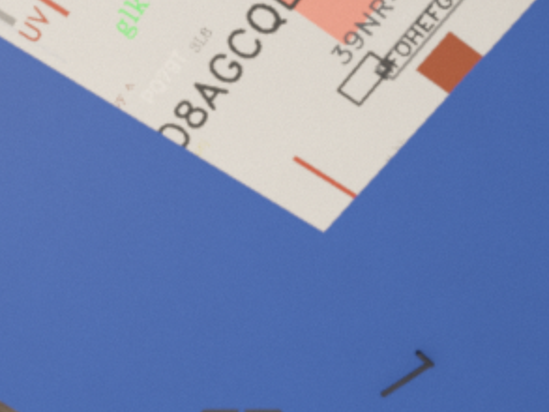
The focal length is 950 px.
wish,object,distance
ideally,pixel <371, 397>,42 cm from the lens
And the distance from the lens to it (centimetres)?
Roughly 54.1 cm.
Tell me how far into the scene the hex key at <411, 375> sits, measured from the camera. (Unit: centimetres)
About 53.1 cm.
